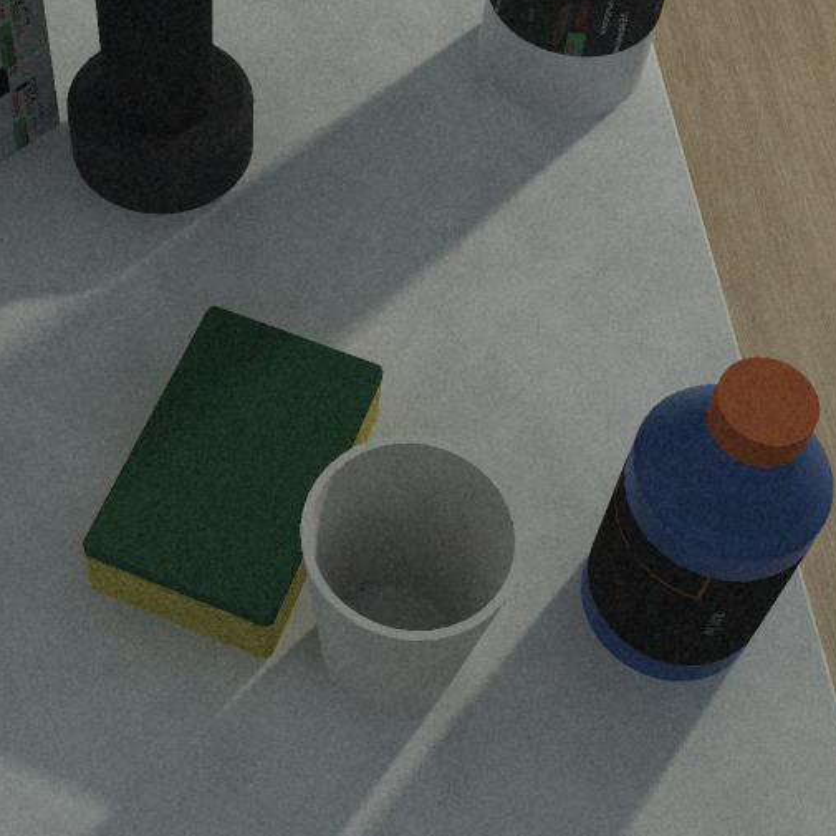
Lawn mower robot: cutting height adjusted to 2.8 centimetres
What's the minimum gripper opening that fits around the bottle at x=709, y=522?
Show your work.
Distance from the camera ~ 50.2 cm
Opposite edges: (621, 472), (800, 561)
Span in the image = sqrt((800 - 621)**2 + (561 - 472)**2) = 200 px
Focal length ~ 1630 px
True span = distance from the camera * span in the image / focal length = 50.2 * 200 / 1630 = 6.2 cm
